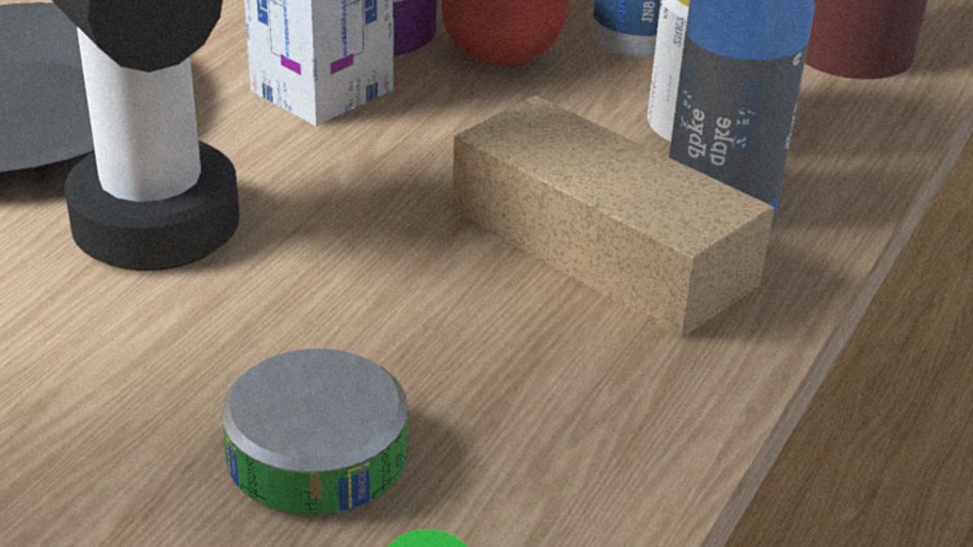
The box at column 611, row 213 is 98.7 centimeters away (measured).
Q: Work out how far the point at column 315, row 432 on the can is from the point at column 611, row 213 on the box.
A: 27.5 centimeters
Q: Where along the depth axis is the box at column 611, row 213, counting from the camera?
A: Based on your figure, 98.7 centimeters.
